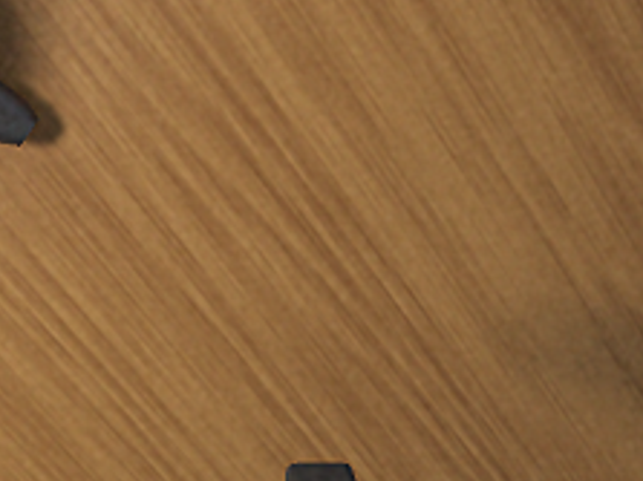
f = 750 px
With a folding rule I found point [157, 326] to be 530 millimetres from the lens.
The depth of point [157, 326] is 530 millimetres.
